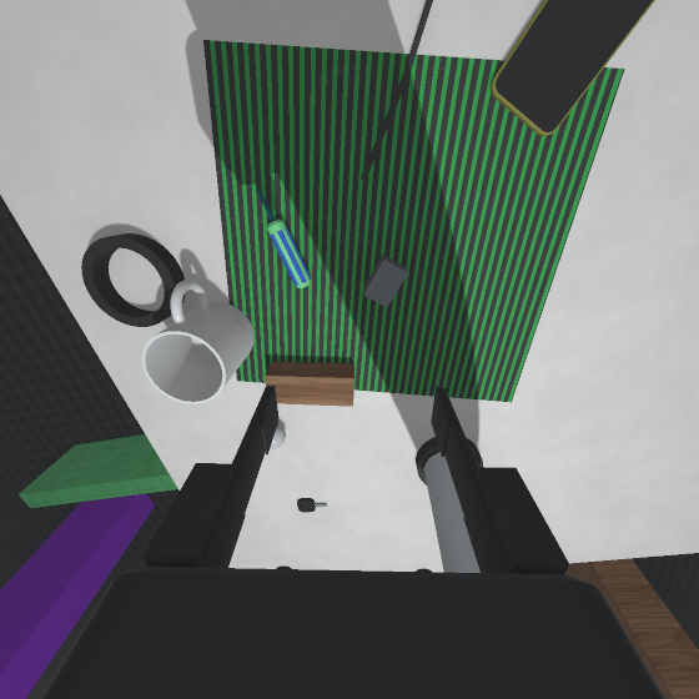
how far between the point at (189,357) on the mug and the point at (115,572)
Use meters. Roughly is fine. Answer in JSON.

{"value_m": 2.41}

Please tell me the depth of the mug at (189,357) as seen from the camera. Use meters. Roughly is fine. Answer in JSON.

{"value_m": 0.38}

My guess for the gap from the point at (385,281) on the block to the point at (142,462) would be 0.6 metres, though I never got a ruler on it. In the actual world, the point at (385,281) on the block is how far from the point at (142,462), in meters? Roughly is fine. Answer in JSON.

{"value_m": 1.39}

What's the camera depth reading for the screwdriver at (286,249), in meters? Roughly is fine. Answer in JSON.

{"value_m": 0.33}

